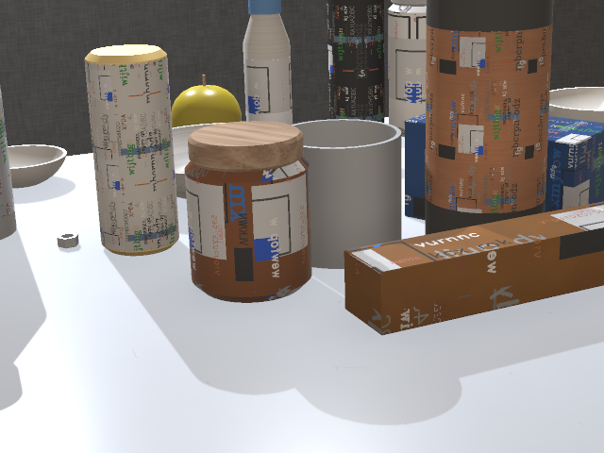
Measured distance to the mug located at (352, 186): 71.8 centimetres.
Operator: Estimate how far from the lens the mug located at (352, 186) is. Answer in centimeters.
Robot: That's 71.8 centimetres.
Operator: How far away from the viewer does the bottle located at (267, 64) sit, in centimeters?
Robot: 104.5 centimetres from the camera.
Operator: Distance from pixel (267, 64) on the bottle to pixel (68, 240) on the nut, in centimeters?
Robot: 33.1 centimetres
